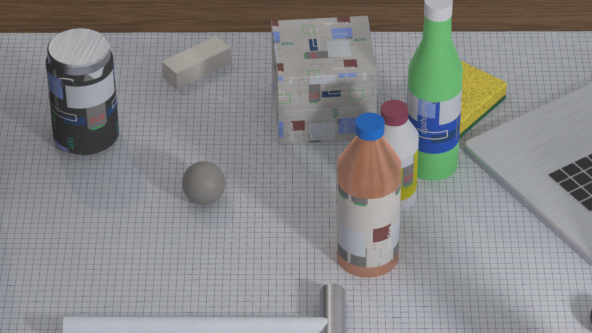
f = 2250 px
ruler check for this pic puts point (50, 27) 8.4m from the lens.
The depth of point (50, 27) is 8.4m.
